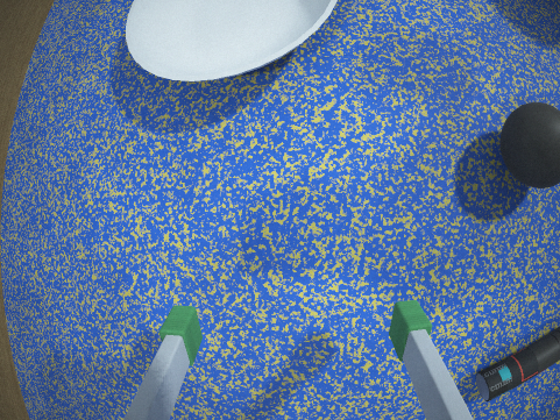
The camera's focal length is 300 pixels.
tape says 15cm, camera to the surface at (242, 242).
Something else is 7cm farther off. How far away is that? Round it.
22cm
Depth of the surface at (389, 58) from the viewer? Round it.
15cm
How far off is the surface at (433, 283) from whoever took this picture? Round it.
13cm
